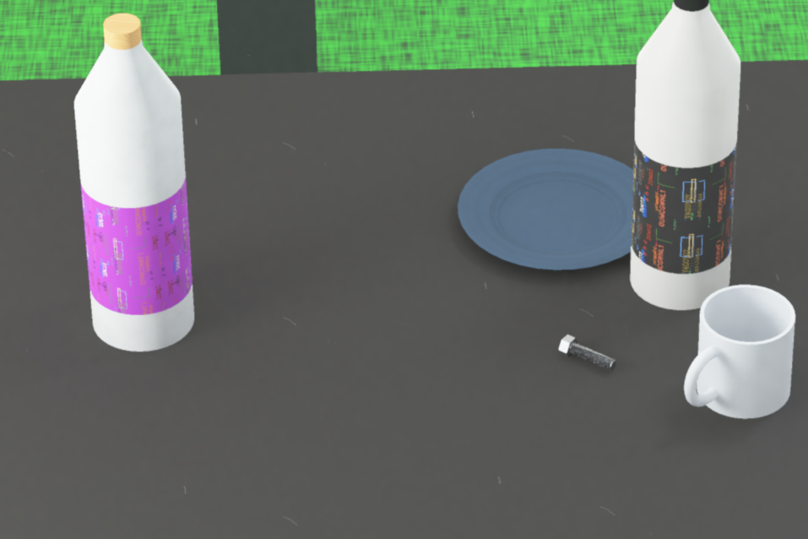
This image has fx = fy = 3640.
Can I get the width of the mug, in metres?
0.08
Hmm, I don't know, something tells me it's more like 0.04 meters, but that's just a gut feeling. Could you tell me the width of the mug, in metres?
0.08
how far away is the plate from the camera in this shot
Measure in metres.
3.3
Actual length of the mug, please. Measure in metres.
0.11
